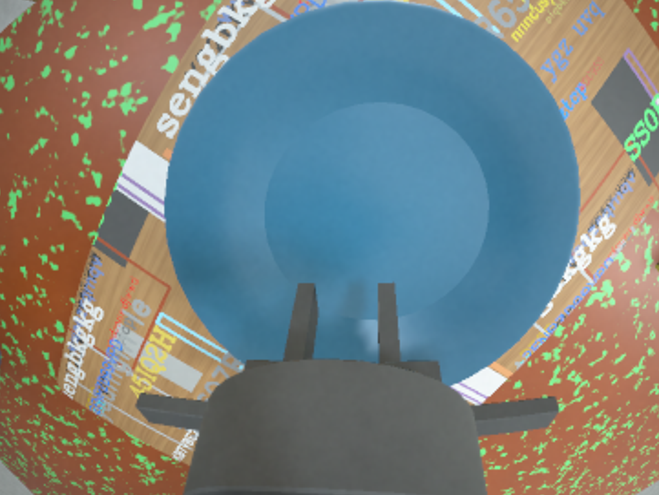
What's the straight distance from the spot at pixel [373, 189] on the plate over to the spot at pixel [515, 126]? ~6.9 cm
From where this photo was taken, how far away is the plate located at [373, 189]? ~16.2 cm
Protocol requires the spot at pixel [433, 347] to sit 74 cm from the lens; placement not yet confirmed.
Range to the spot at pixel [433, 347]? ~18.1 cm
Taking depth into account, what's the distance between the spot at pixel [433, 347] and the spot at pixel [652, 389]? ~25.1 cm
